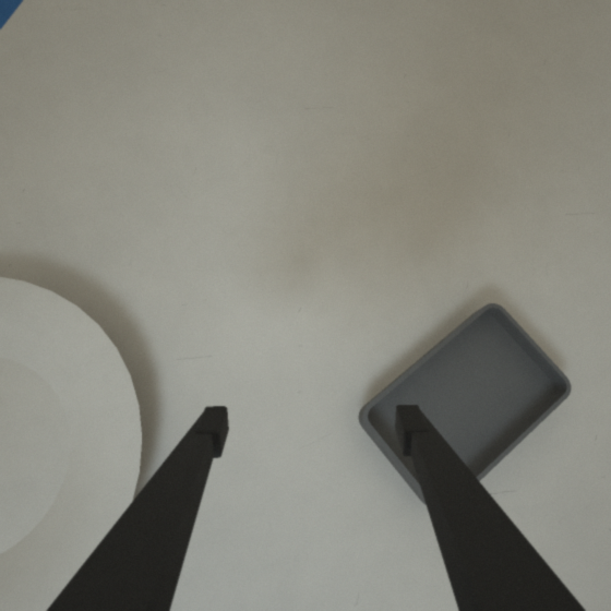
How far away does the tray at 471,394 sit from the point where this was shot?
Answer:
0.234 meters.
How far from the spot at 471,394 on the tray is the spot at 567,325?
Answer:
0.066 meters.
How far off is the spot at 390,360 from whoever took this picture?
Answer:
0.239 meters.
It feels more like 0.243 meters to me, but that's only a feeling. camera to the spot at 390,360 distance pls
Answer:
0.239 meters.
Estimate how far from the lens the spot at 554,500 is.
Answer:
0.226 meters.
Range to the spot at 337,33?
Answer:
0.292 meters.
